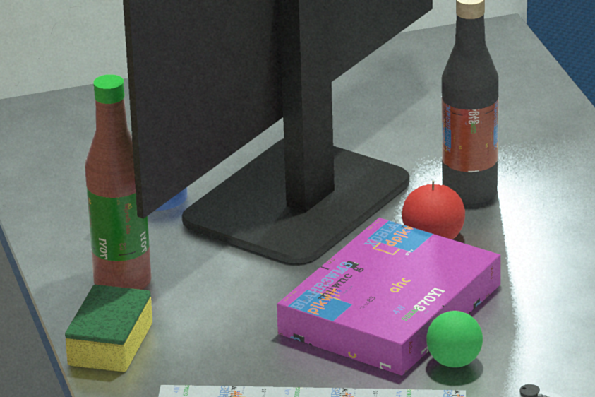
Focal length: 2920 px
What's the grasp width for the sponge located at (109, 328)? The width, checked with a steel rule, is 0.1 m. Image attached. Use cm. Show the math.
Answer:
Real size ~ 10.0 cm, as given
No estimate is needed, so the answer is 10.0 cm.
